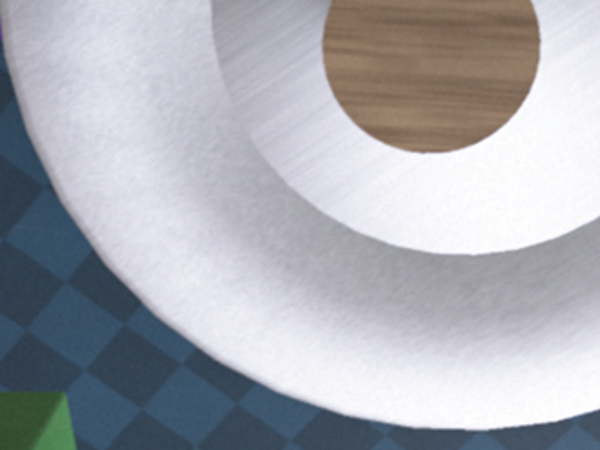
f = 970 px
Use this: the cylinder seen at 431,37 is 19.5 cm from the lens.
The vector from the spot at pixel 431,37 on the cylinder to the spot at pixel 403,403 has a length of 11.6 cm.
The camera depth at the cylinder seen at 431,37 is 19.5 cm.
